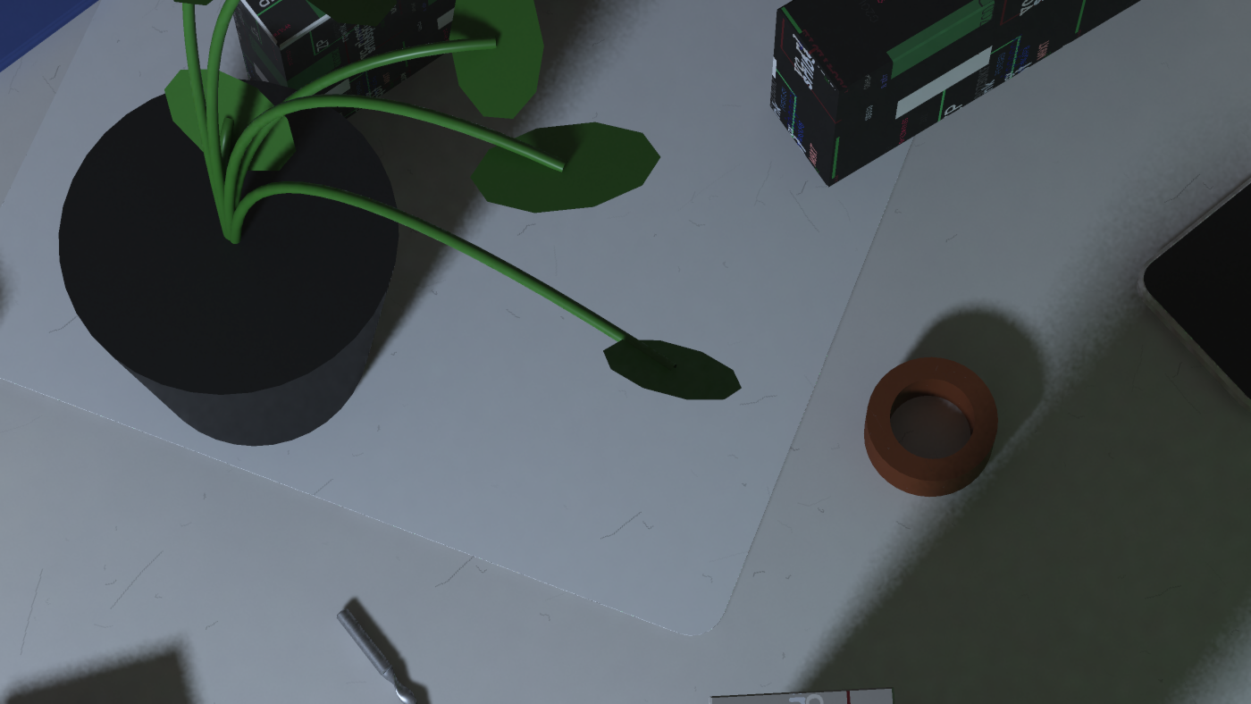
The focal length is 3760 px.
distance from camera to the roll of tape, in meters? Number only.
1.43
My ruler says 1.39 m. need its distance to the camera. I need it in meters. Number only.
1.39
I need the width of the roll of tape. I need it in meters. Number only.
0.05
